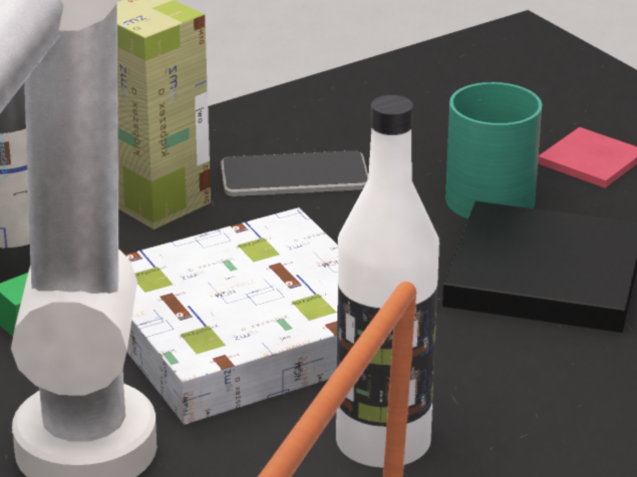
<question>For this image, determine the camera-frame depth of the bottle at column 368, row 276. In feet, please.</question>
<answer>4.6</answer>
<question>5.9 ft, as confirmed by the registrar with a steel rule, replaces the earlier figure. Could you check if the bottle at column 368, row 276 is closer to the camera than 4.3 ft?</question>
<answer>no</answer>
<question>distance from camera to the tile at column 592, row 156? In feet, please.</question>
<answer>8</answer>
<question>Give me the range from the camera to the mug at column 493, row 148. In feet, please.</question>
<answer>7.4</answer>
